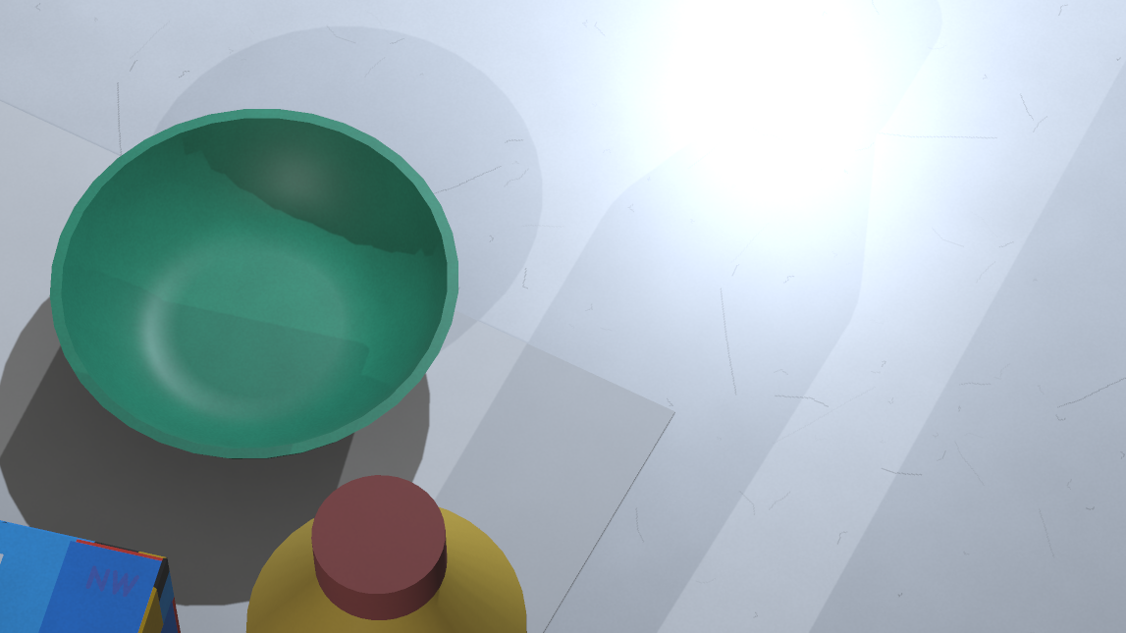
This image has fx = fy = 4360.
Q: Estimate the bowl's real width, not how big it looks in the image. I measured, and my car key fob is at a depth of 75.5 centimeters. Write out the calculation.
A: Distance from the camera ≈ 114.4 cm
Edges: (50, 284), (457, 284)
Size in the image = 457 − 50 = 407 px
Real size = distance from the camera × size in the image ÷ focal length = 114.4 × 407 ÷ 4360 = 10.7 cm
